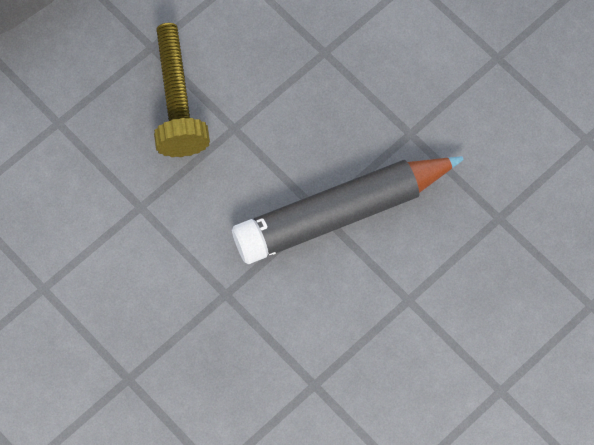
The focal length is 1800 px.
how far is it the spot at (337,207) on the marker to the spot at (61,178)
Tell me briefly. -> Straight line: 10 centimeters.
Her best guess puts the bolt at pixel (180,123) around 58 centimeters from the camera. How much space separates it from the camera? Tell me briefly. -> 62.7 centimeters.
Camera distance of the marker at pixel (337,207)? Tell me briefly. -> I'd estimate 62 centimeters.
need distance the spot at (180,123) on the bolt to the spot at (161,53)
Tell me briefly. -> Close to 3.3 centimeters.
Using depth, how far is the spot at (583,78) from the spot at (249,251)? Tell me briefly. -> That's roughly 14.1 centimeters.
